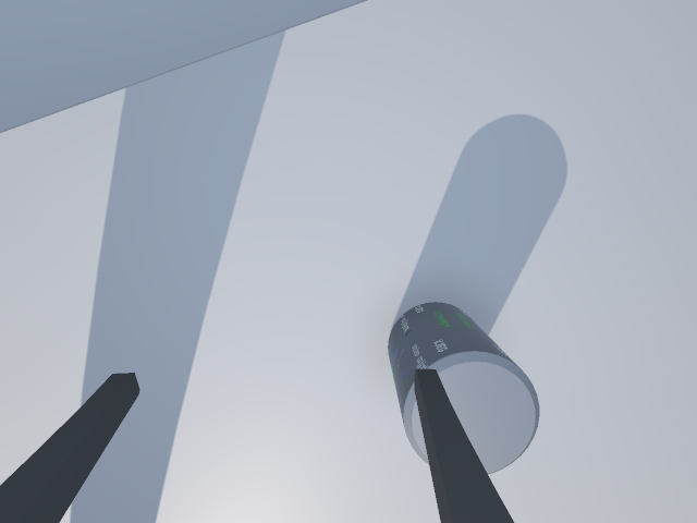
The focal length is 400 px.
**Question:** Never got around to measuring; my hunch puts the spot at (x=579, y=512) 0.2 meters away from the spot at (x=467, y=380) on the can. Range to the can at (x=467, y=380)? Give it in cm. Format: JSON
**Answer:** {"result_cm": 20.9}

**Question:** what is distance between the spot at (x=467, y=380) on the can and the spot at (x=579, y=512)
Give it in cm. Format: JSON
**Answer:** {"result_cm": 24.6}

